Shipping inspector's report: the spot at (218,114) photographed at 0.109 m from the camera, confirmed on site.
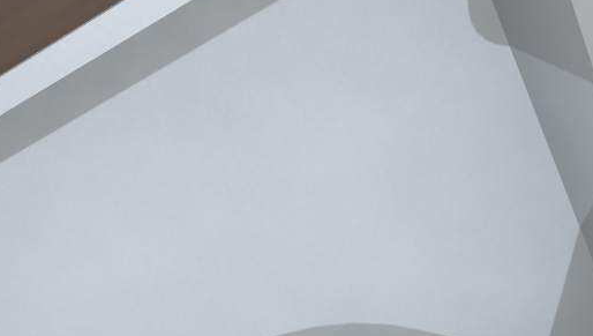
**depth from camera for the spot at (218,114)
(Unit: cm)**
The depth is 10.9 centimetres.

